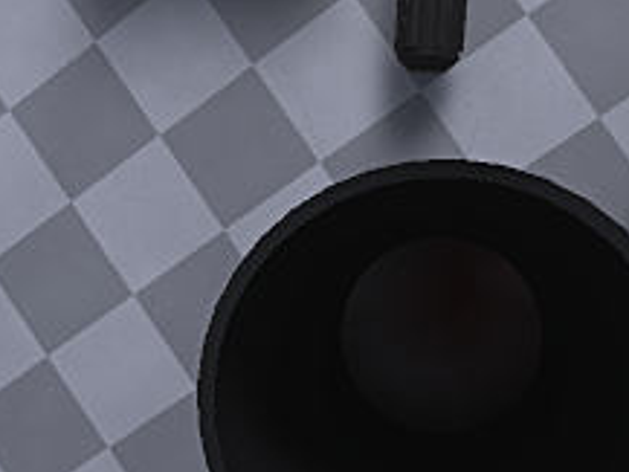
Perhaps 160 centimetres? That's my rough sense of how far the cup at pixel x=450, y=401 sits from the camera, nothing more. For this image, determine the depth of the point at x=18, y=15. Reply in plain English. The distance between the lens and the point at x=18, y=15 is 30 centimetres.
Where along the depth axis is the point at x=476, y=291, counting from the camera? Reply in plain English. Relative to the camera, the point at x=476, y=291 sits at a depth of 28.3 centimetres.
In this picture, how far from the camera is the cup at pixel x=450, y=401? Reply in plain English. The depth at the cup at pixel x=450, y=401 is 28.5 centimetres.
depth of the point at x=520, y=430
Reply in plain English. Seen from the camera, the point at x=520, y=430 lies at a depth of 26.2 centimetres.
